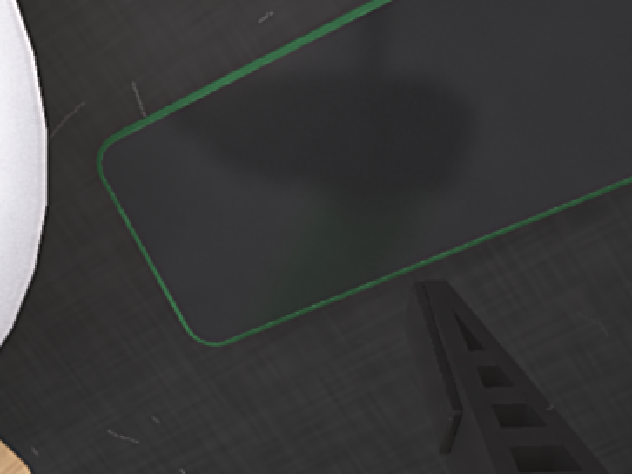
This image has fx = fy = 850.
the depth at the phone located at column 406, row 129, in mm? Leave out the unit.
247

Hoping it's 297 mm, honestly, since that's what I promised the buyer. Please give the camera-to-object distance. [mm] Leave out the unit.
247

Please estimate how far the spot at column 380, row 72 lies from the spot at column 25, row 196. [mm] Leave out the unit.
110

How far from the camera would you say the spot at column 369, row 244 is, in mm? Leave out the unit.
260

